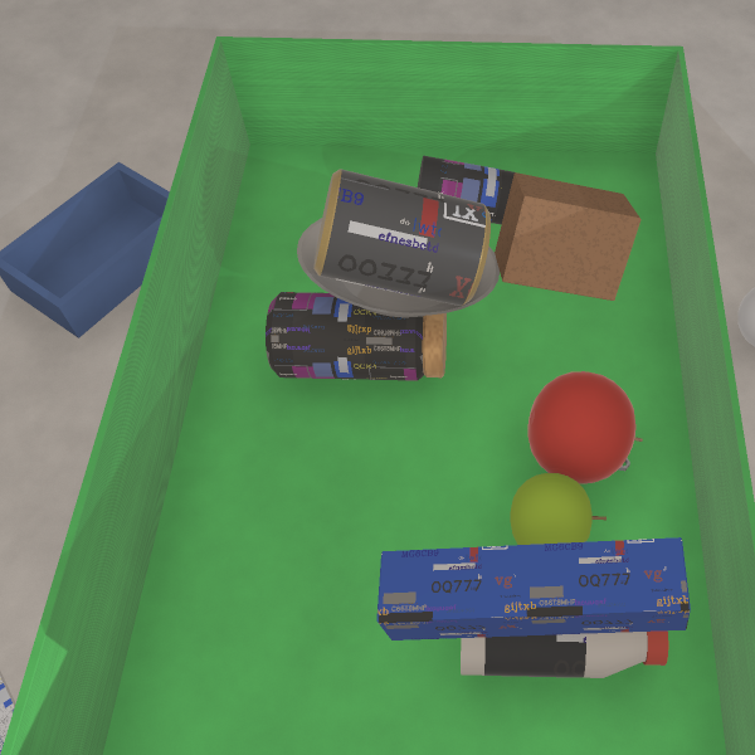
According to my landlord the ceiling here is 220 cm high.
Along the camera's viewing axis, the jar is 66 cm out.
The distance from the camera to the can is 59 cm.
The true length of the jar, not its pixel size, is 13 cm.
